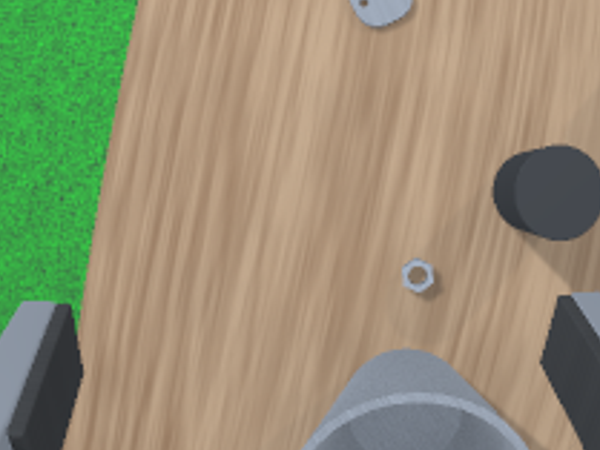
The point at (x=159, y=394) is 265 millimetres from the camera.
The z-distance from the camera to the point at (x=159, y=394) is 265 millimetres.
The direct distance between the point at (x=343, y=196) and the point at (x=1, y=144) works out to 995 millimetres.
